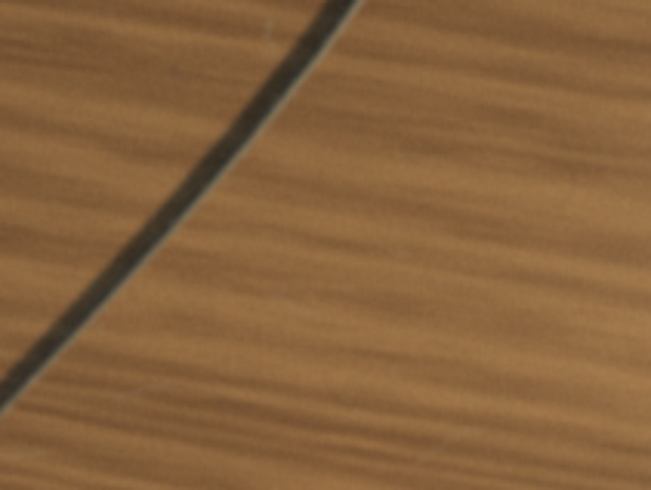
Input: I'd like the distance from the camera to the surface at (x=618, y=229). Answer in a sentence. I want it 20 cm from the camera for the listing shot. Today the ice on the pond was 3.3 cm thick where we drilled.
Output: The surface at (x=618, y=229) sits 32.2 cm from the camera.
